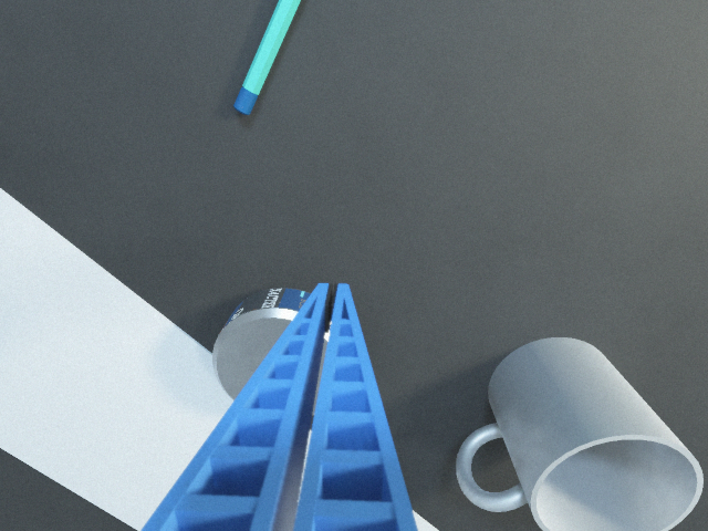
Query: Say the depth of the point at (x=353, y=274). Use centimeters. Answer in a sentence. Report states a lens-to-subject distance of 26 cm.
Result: The camera is 26 cm from the point at (x=353, y=274).
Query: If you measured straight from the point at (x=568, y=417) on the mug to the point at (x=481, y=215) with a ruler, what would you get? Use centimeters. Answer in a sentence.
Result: It comes to 12 cm.
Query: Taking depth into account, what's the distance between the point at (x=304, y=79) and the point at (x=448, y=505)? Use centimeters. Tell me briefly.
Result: Straight line: 34.4 cm.
